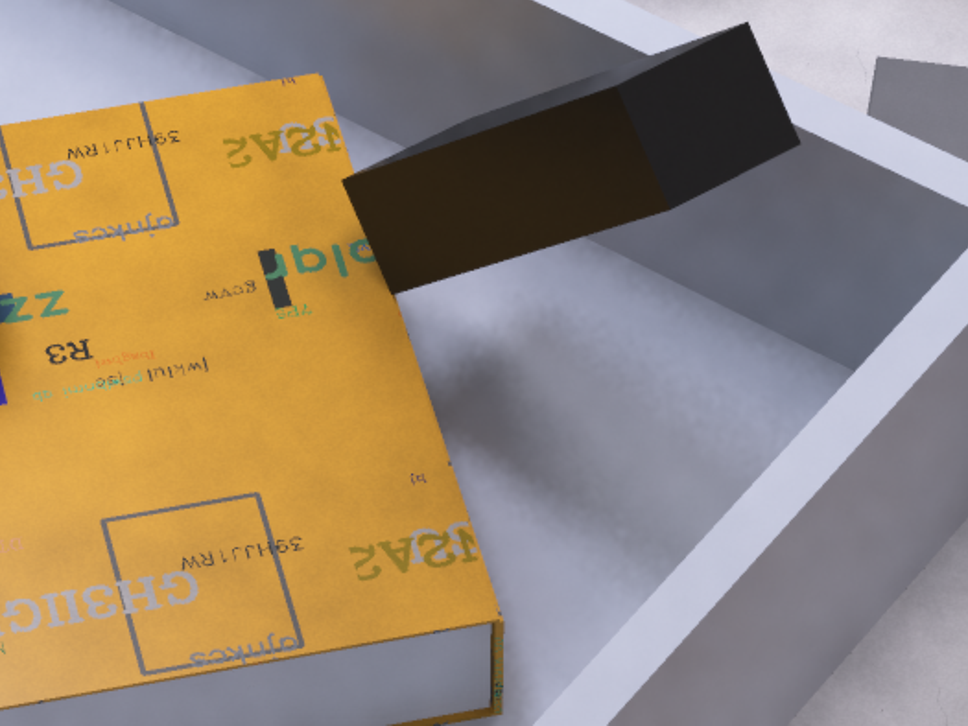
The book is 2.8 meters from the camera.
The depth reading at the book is 2.8 meters.
